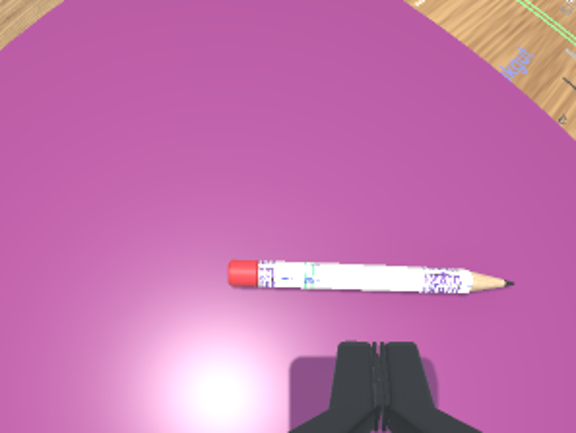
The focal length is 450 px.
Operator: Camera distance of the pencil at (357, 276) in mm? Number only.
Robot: 156
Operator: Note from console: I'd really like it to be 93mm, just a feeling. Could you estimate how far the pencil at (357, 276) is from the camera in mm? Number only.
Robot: 156
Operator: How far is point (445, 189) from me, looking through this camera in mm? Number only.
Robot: 181
